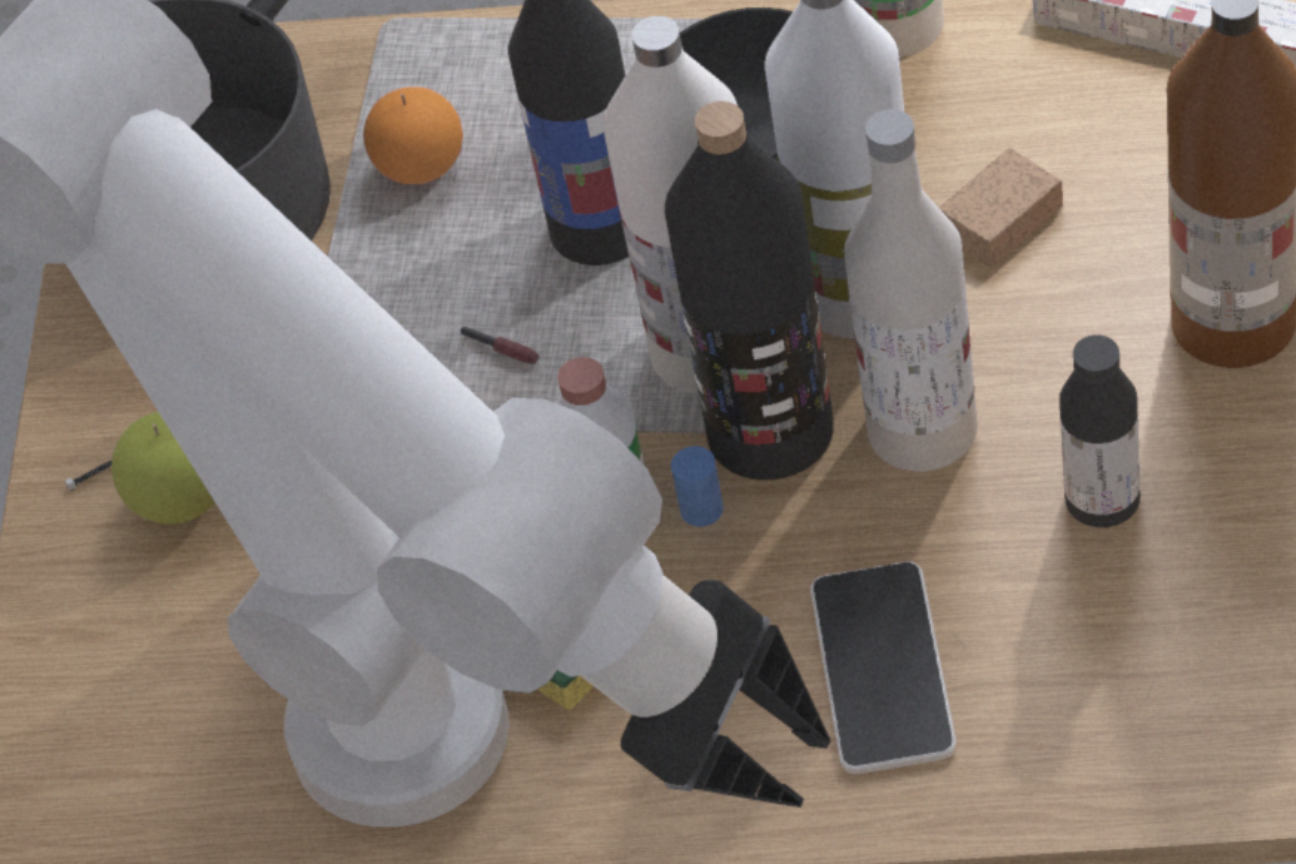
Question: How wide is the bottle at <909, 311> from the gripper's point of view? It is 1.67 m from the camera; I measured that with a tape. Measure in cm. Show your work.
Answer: Distance ≈ 167.0 cm (given)
Edge pixels: (849, 295), (963, 285)
Size in the image = sqrt((963 - 849)^2 + (295 - 285)^2) = 114 px
Focal length ≈ 3490 px
True size = distance * size in the image / focal length = 167.0 * 114 / 3490 = 5.5 cm
